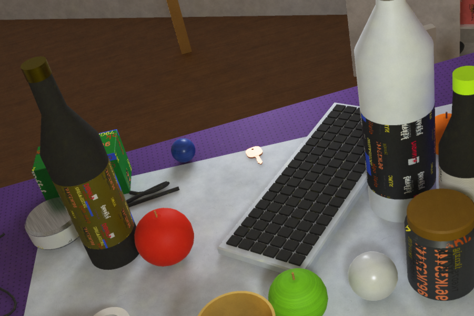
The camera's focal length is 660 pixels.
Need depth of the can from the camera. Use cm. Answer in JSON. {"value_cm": 95}
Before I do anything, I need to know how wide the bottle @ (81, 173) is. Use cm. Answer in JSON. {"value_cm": 7.4}
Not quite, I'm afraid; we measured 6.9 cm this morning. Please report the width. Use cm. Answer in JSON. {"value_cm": 6.9}
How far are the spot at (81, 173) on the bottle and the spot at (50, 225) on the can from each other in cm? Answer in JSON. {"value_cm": 16.9}
